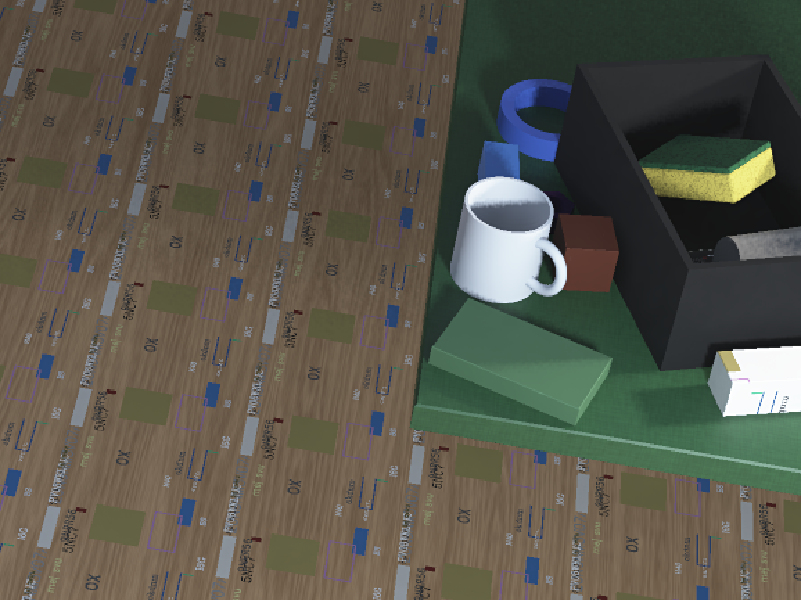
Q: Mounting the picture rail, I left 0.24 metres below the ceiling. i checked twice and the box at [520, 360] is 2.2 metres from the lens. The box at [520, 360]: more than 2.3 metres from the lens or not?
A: no
